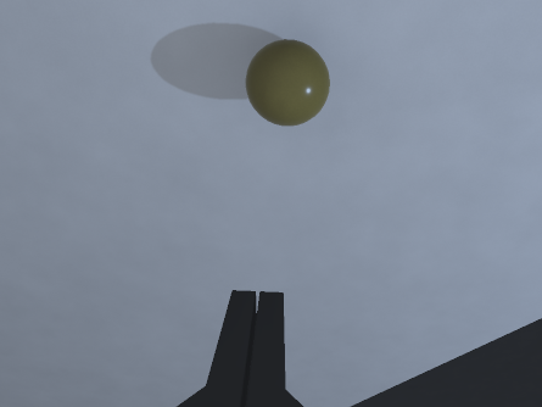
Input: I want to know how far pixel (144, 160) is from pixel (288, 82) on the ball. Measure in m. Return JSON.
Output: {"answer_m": 0.12}
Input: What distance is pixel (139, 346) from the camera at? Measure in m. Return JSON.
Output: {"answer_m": 0.42}
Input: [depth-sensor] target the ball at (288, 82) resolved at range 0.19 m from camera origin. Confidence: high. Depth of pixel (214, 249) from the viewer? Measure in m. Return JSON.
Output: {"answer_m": 0.32}
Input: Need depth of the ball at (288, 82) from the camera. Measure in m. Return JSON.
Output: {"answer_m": 0.19}
